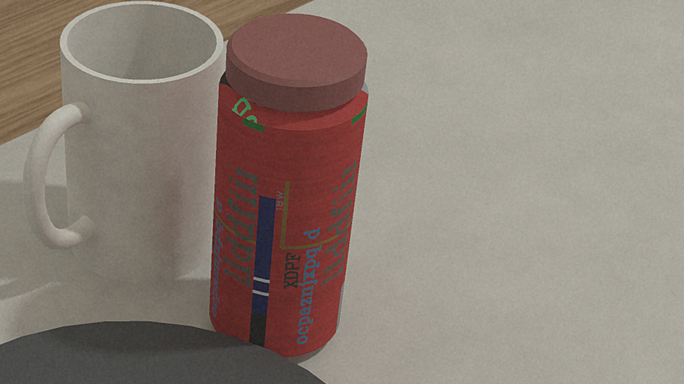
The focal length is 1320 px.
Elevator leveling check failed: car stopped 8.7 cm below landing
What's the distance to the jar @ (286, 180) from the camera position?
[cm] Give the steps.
Actual size ≈ 5.8 cm
Opposite edges: (215, 175), (355, 193)
Size in pixels = sqrt((355 - 215)^2 + (193 - 175)^2) = 141 px
Depth = focal length * actual size / size in pixels = 1320 * 5.8 / 141 = 54.3 cm
